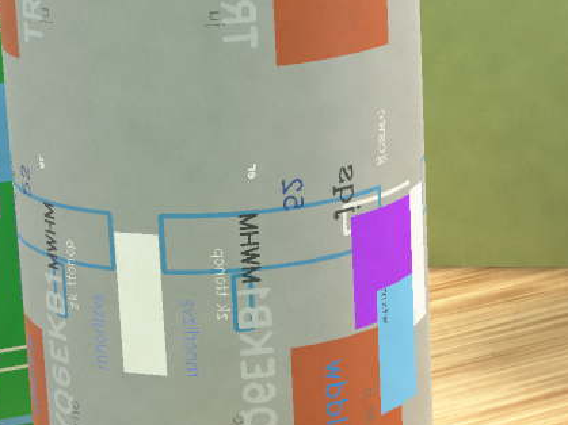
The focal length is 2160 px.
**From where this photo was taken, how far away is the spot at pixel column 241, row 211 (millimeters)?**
315 millimeters

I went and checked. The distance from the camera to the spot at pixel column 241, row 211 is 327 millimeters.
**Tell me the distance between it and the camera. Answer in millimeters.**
327 millimeters

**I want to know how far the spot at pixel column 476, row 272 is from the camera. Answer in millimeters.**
520 millimeters

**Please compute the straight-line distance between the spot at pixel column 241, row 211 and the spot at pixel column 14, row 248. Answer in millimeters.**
94 millimeters

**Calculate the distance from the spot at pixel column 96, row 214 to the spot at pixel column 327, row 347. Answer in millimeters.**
42 millimeters

